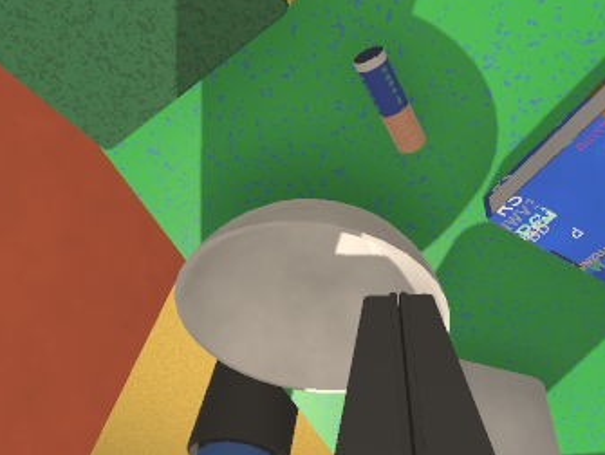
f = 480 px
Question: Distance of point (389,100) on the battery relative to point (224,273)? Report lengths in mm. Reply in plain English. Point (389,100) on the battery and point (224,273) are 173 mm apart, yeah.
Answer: Straight line: 173 mm.

